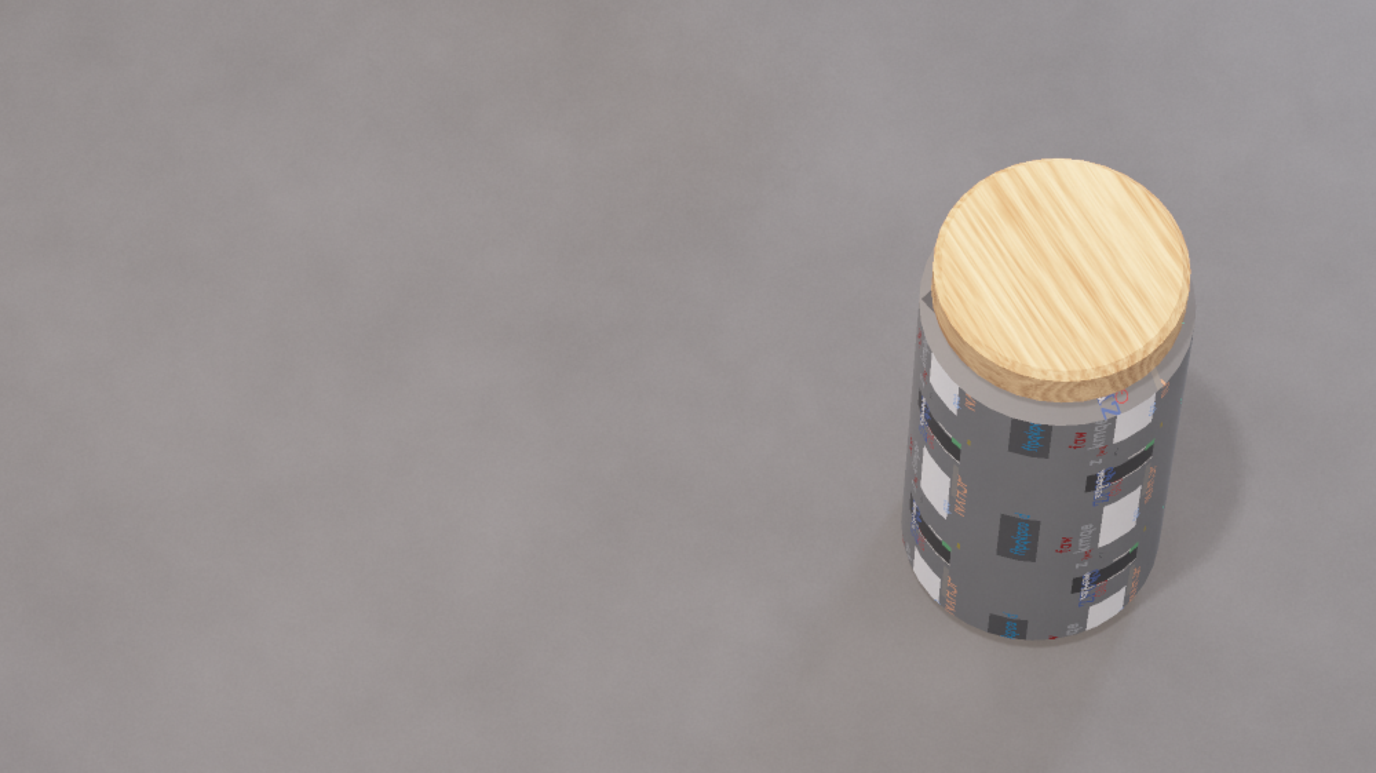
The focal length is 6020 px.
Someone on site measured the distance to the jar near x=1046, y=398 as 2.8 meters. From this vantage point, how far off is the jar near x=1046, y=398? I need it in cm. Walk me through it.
Distance from the camera: about 280.0 cm (your figure)
So the depth is 280.0 cm.
